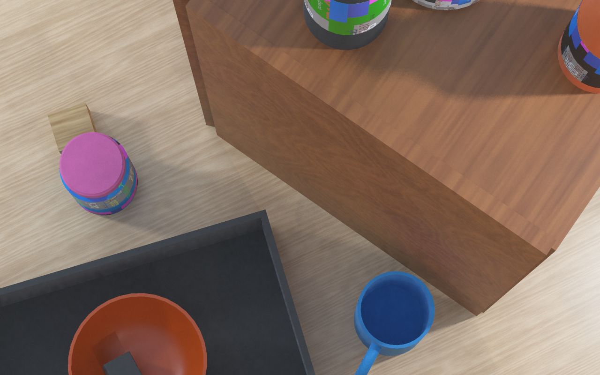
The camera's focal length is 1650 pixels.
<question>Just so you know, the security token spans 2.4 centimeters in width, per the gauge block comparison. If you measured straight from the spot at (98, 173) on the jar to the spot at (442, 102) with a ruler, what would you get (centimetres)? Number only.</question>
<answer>44.4</answer>
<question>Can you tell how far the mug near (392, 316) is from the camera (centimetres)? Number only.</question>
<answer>155.9</answer>
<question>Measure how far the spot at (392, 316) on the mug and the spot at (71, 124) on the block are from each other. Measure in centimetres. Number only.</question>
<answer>35.3</answer>
